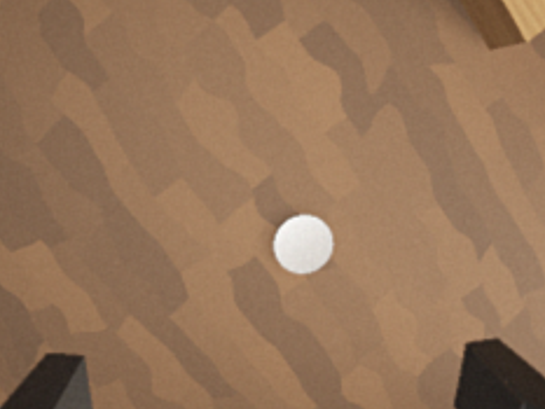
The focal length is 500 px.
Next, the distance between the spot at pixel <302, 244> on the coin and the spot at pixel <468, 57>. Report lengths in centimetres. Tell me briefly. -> About 11.5cm, straight-line.
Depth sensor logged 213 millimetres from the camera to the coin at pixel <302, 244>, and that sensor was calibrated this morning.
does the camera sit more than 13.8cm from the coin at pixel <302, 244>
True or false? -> true
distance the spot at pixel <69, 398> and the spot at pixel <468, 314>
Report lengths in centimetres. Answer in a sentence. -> It comes to 20.1cm.
